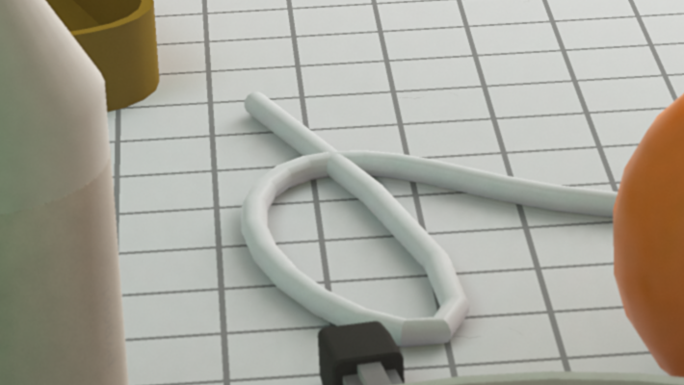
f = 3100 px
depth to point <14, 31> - 57 centimeters
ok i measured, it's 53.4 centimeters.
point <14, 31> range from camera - 53.4 centimeters
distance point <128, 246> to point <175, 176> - 4.3 centimeters
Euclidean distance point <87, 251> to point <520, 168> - 22.1 centimeters
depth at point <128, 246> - 71.5 centimeters
